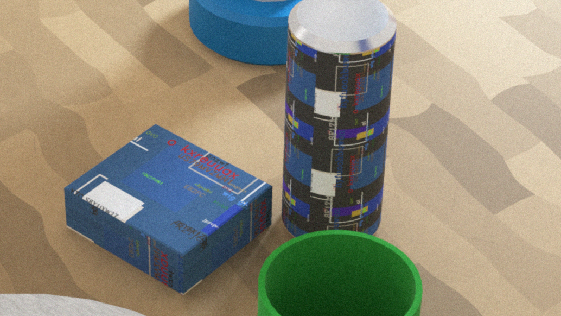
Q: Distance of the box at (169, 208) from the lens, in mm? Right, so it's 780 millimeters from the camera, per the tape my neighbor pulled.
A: 780 millimeters
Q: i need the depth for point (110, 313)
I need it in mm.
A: 736 millimeters
